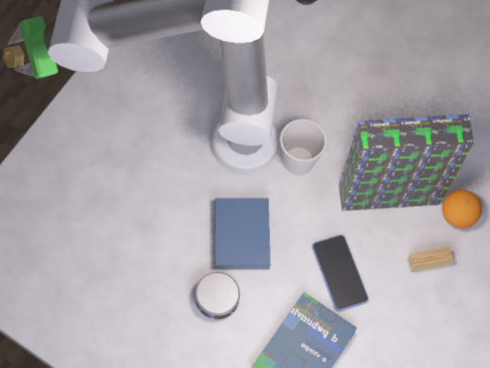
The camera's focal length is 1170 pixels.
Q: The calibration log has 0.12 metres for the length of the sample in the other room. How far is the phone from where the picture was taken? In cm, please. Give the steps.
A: True size ≈ 14.0 cm
Opposite edges: (327, 238), (353, 306)
Size in pixels = sqrt((353 - 327)^2 + (306 - 238)^2) = 73 px
Depth = focal length * true size / size in pixels = 1170 * 14.0 / 73 = 224.4 cm
